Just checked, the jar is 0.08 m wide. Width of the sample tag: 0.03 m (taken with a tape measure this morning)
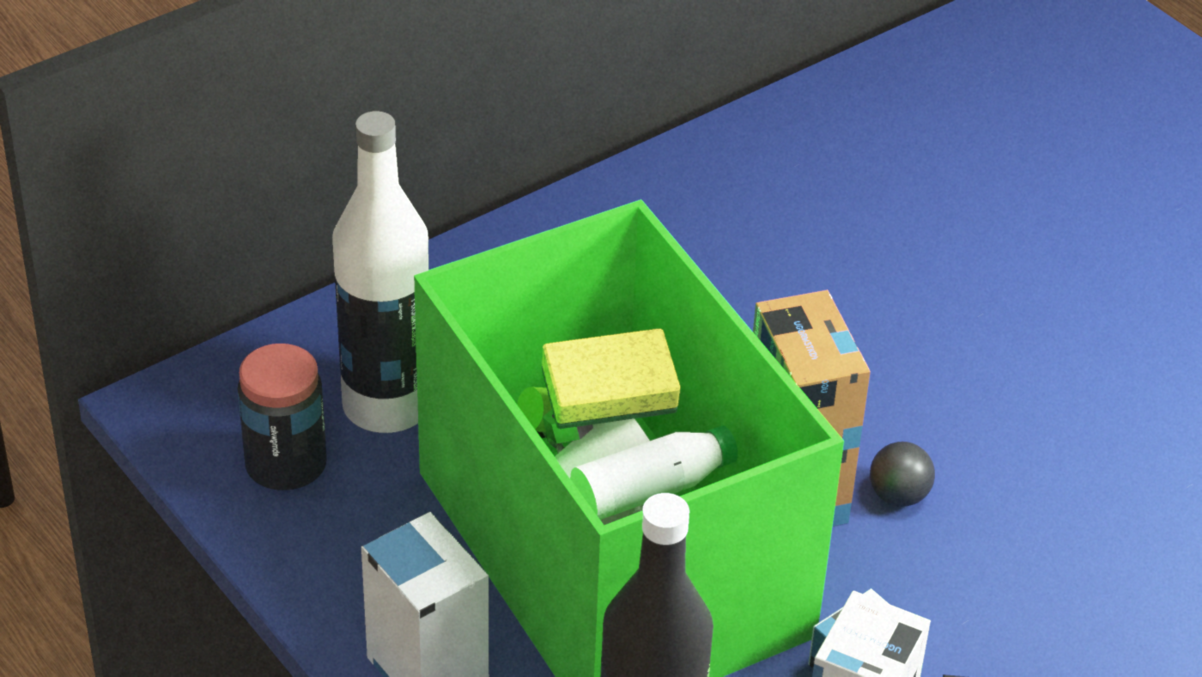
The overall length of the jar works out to 0.15 m.
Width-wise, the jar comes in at 0.08 m.
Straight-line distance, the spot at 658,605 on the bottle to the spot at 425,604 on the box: 0.25 m.
